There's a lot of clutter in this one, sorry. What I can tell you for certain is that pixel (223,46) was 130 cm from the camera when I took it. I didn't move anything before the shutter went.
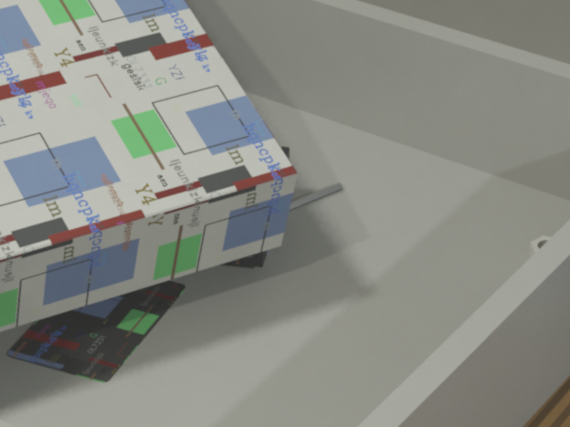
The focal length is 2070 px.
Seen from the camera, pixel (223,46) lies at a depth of 130 cm.
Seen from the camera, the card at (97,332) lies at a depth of 109.1 cm.
